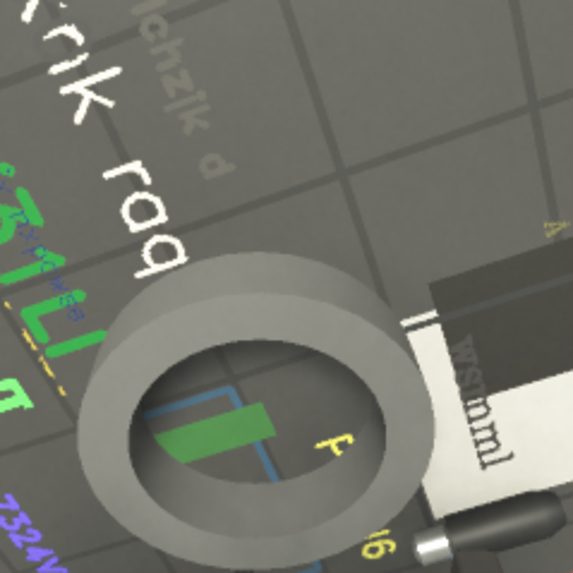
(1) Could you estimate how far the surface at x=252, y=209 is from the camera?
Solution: around 197 millimeters
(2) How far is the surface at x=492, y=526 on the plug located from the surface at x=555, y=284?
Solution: around 89 millimeters
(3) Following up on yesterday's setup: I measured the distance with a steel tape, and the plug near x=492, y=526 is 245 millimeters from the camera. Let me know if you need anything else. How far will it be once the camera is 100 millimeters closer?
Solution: 145 millimeters
